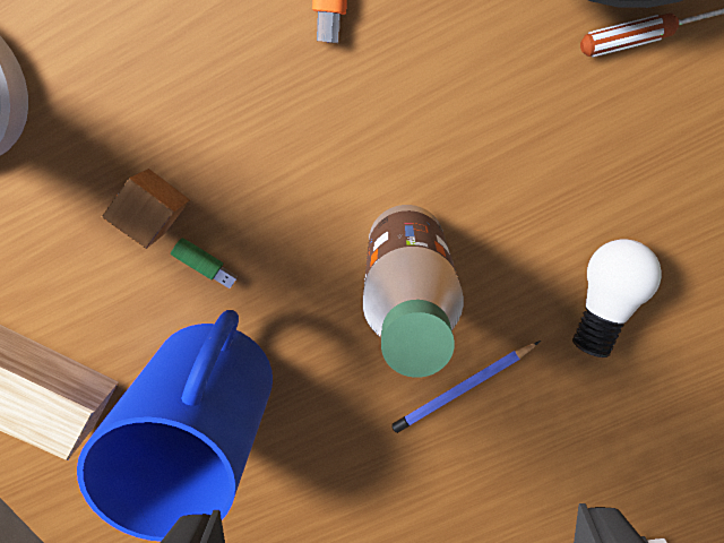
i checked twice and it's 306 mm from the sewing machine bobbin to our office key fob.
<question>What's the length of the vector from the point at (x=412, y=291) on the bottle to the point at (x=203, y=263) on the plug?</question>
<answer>About 165 mm.</answer>
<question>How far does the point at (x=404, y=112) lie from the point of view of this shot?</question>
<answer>About 333 mm.</answer>
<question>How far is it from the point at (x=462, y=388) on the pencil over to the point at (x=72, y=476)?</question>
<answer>About 296 mm.</answer>
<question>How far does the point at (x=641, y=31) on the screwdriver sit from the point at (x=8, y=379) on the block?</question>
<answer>About 424 mm.</answer>
